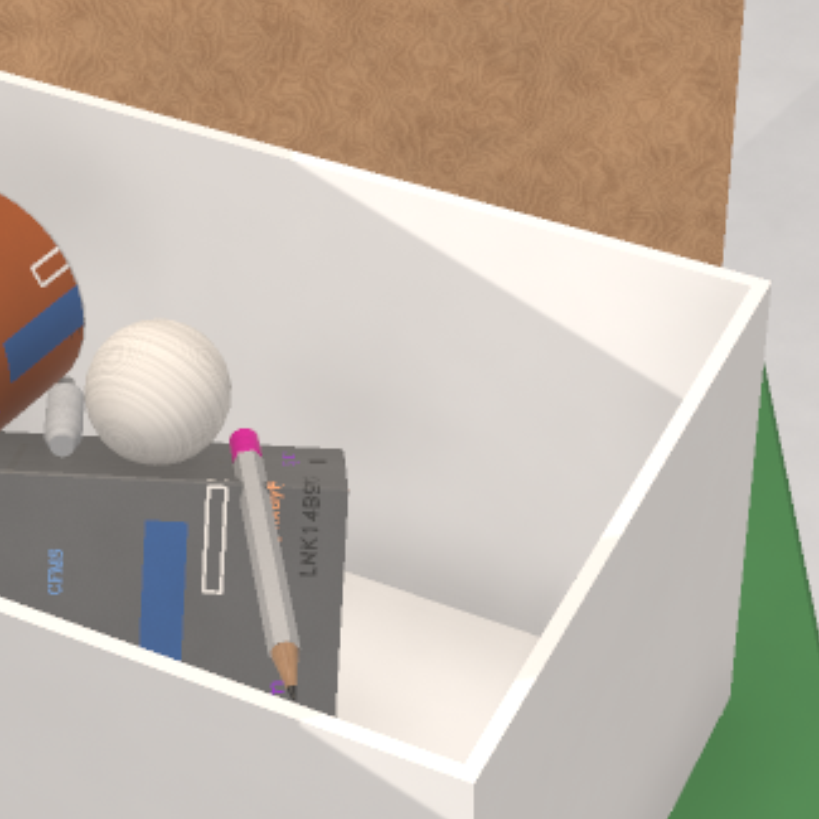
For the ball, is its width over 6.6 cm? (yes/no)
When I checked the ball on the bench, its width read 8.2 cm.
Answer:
Yes.
